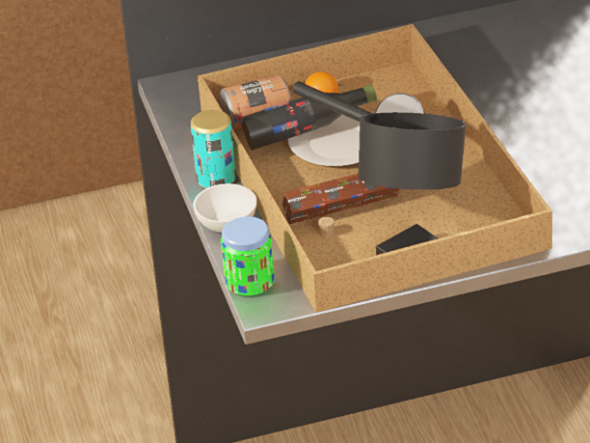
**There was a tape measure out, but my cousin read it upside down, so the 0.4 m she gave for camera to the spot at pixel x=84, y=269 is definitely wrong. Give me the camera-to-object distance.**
around 5.18 m

